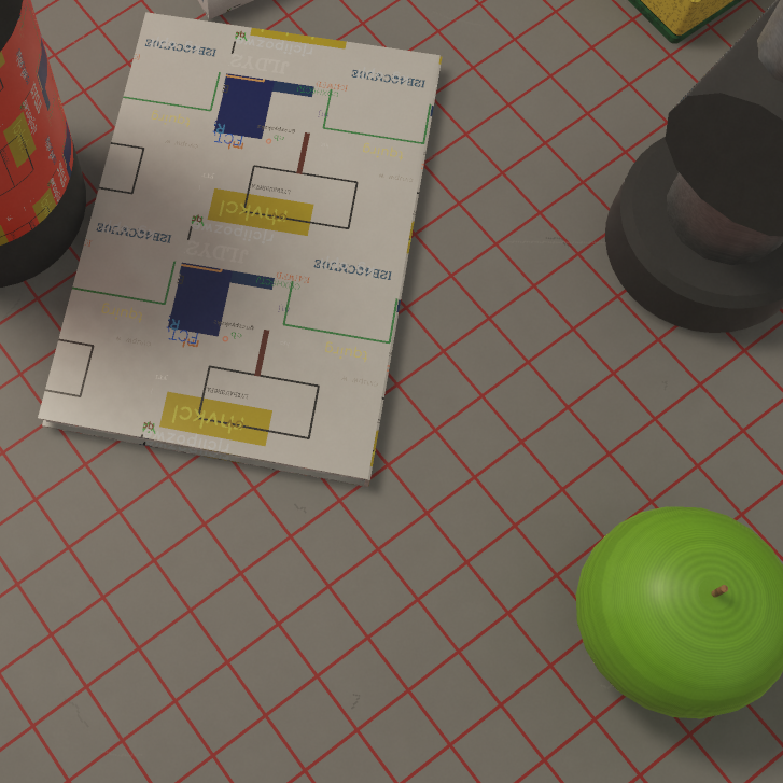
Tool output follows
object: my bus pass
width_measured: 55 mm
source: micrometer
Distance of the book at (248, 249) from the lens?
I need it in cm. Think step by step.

True span ~ 14.3 cm
Opposite edges: (92, 217), (405, 271)
Apparent span = sqrt((405 - 92)**2 + (271 - 217)**2) = 318 px
Focal length ~ 1260 px
Depth = focal length * true span / apparent span = 1260 * 14.3 / 318 = 56.7 cm
